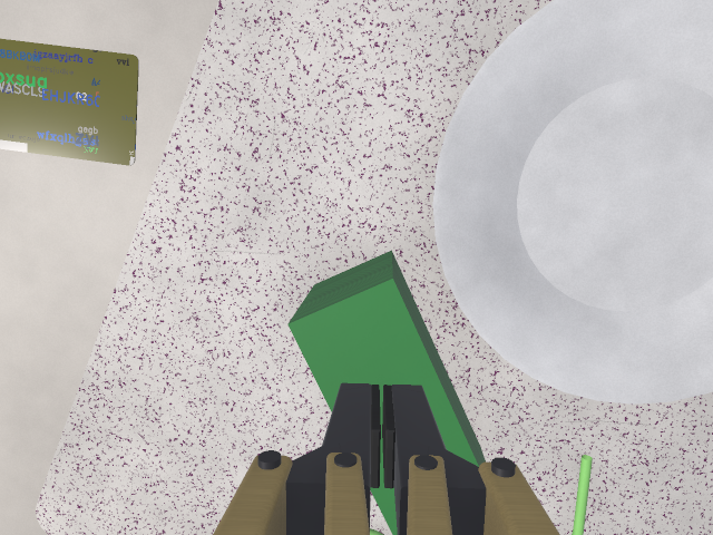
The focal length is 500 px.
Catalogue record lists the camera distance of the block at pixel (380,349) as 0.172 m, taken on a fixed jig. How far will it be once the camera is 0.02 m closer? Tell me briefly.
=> It works out to 0.152 m.
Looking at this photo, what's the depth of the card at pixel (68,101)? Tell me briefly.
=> The camera is 0.225 m from the card at pixel (68,101).
